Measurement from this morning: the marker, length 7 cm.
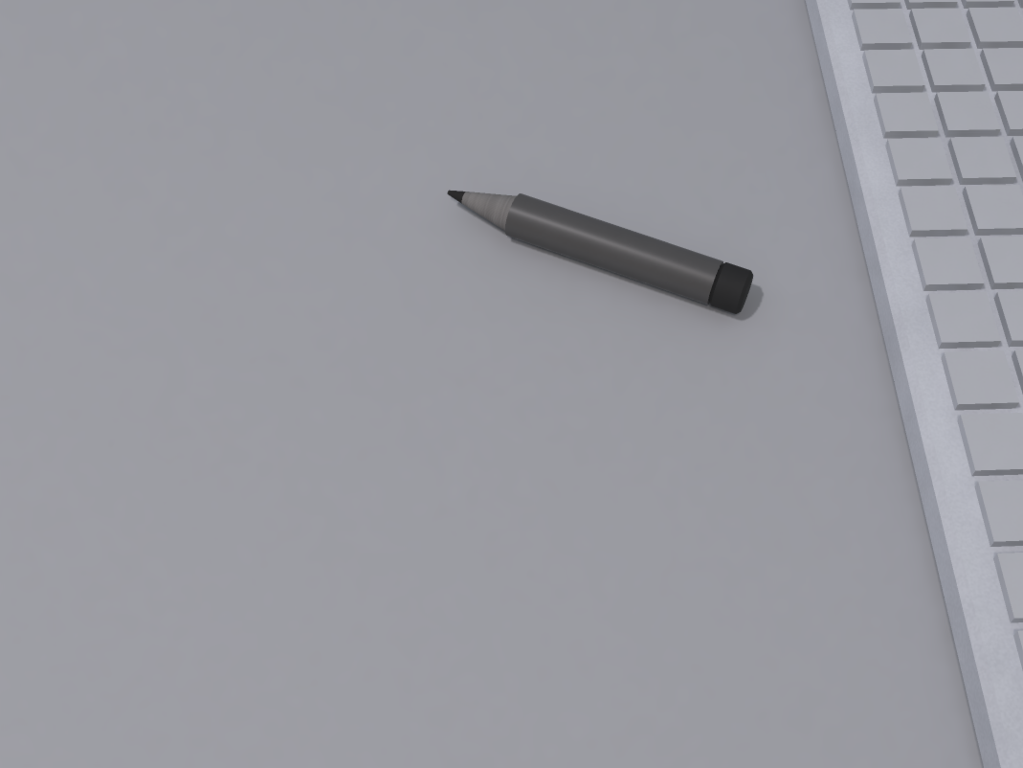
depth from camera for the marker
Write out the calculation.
Real size = 7.0 cm (from the question)
Edges: (448, 192), (747, 293)
Size in pixels = sqrt((747 - 448)^2 + (293 - 192)^2) = 316 px
Focal length ≈ 1210 px
Depth = focal length * real size / size in pixels = 1210 * 7.0 / 316 = 26.8 cm
